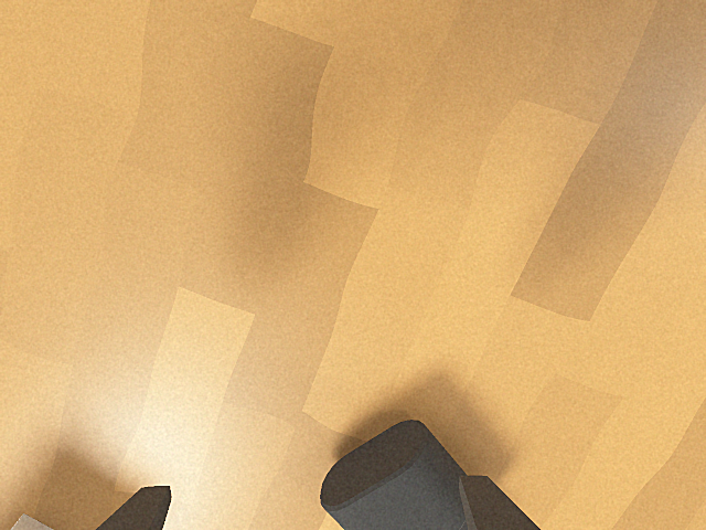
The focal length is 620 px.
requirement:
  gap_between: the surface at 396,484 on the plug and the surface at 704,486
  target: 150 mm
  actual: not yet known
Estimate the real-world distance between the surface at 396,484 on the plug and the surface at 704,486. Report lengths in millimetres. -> 110 mm
